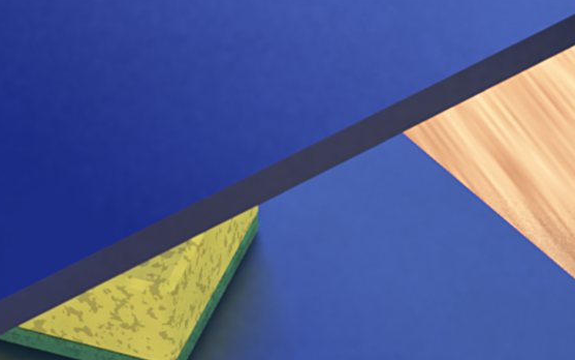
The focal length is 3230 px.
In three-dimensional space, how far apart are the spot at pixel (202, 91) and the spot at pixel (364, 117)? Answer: 38 millimetres
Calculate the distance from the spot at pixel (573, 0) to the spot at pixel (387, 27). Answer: 45 millimetres
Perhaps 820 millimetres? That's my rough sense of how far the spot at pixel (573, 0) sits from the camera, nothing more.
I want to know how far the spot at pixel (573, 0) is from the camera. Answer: 768 millimetres
